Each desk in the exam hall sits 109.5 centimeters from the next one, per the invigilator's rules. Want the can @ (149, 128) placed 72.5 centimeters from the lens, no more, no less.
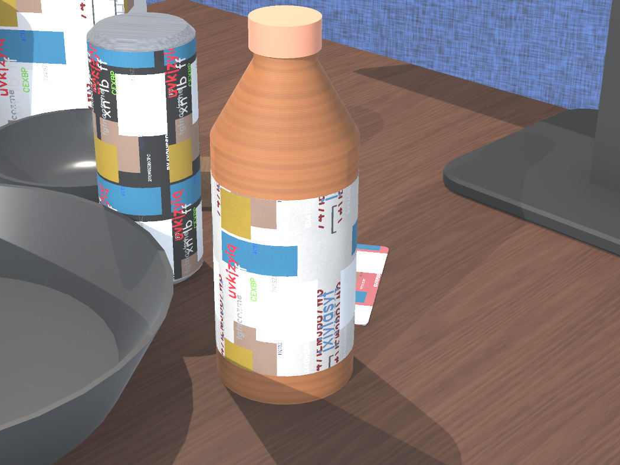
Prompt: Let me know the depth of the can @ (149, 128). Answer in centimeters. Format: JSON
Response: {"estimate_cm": 58.1}

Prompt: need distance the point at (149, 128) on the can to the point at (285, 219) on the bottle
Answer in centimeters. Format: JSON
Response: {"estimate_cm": 12.2}

